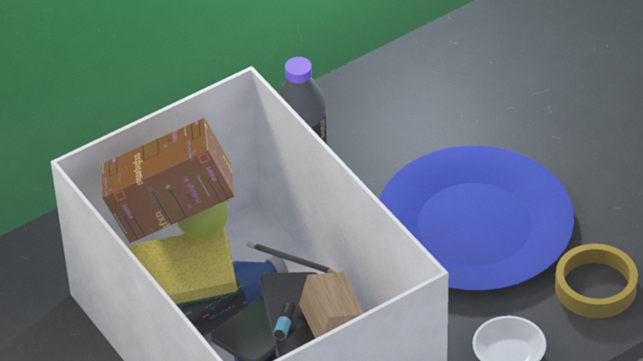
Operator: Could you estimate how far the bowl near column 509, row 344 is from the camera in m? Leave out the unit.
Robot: 2.86
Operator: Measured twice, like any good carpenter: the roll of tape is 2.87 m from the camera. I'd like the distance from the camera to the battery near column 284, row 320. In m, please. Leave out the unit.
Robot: 2.74
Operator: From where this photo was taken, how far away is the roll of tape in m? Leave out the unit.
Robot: 2.87
